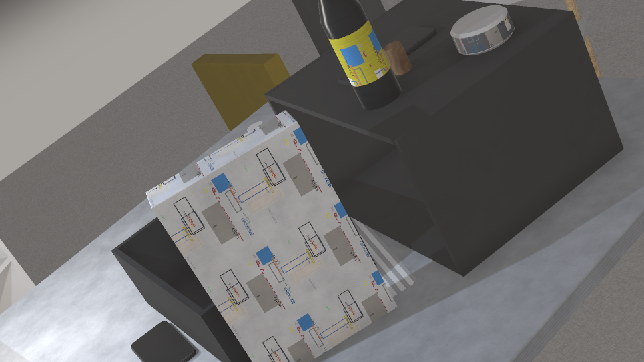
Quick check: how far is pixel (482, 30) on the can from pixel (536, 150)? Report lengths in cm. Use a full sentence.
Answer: The segment joining pixel (482, 30) on the can and pixel (536, 150) has a length of 18.2cm.
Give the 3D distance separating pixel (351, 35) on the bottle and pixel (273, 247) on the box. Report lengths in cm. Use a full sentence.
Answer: A string stretched from pixel (351, 35) on the bottle to pixel (273, 247) on the box would measure 30.1cm.
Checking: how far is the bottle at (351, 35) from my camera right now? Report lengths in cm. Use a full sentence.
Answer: The camera sees the bottle at (351, 35) at a depth of 128.9cm.
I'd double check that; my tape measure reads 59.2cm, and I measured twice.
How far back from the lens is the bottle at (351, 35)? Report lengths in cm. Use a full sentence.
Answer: Relative to the camera, the bottle at (351, 35) sits at a depth of 59.2cm.
